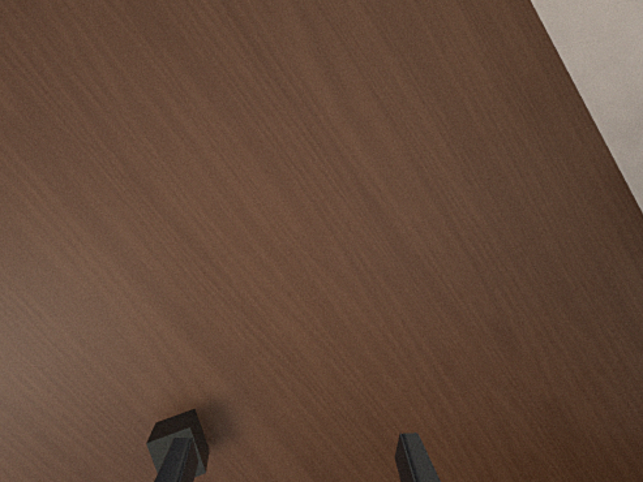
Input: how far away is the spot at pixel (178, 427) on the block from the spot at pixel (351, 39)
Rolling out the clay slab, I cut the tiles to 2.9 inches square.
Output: 14.3 inches
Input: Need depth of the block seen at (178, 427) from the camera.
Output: 10.4 inches
